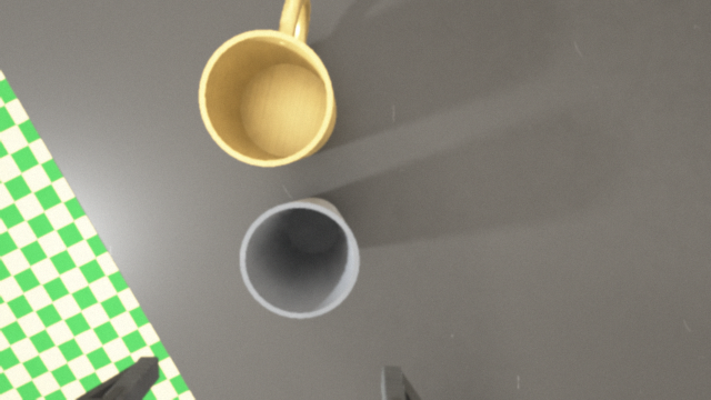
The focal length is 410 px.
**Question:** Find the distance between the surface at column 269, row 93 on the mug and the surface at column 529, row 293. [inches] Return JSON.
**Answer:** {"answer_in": 10.4}

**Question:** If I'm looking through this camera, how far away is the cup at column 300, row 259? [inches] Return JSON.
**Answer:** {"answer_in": 12.3}

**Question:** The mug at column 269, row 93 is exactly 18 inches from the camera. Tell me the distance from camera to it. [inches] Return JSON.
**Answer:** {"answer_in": 18}

